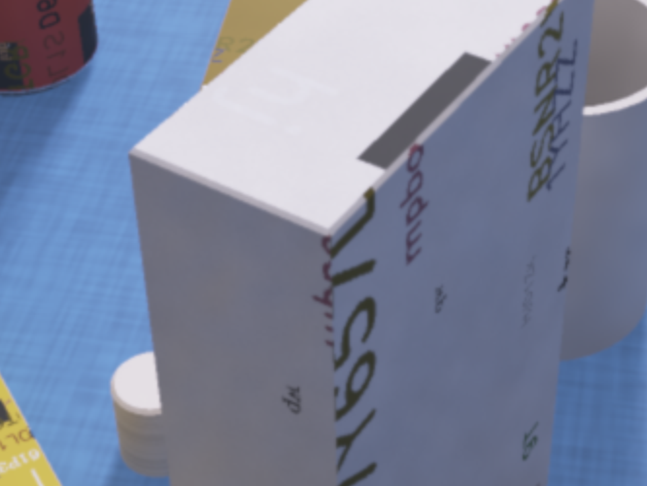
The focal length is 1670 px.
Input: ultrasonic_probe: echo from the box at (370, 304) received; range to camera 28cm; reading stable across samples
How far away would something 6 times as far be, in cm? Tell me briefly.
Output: That comes to 168 cm.
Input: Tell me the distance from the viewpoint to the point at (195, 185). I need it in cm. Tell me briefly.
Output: In camera coordinates, the point at (195, 185) has a depth of 26.9 cm.
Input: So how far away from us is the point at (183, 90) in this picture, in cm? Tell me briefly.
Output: Measured from the camera, the point at (183, 90) is 57.8 cm away.
